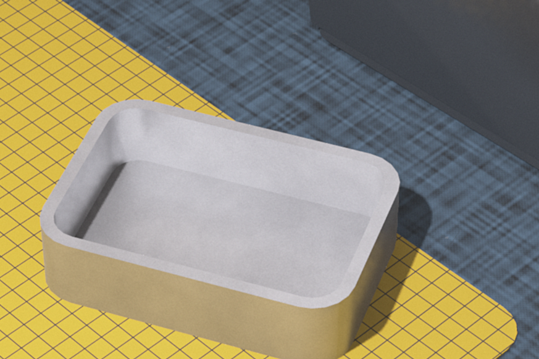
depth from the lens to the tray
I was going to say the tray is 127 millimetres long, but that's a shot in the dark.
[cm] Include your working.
Physical span ≈ 14.2 cm
Opposite edges: (57, 184), (383, 272)
Span in the image = √((383 − 57)² + (272 − 184)²) = 338 px
Focal length ≈ 2320 px
Distance = focal length × physical span / span in the image = 2320 × 14.2 / 338 = 97.5 cm
